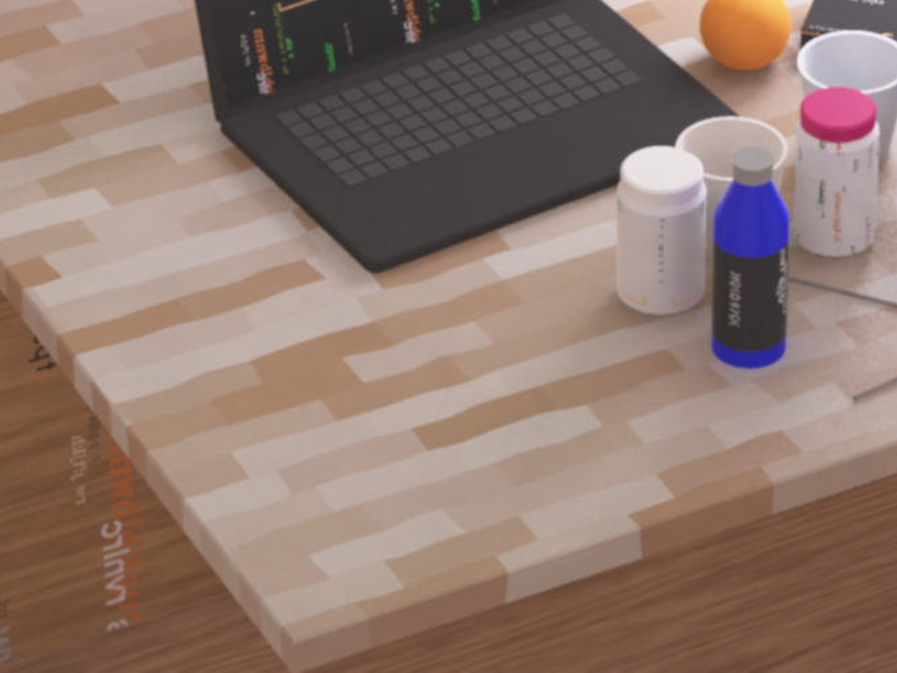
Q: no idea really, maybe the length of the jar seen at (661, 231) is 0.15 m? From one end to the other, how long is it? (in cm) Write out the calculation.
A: Distance from the camera ≈ 414.8 cm
Edge pixels: (660, 147), (660, 315)
Apparent size = 315 - 147 = 168 px
Focal length ≈ 5710 px
Real size = distance from the camera · apparent size / focal length = 414.8 · 168 / 5710 = 12.2 cm
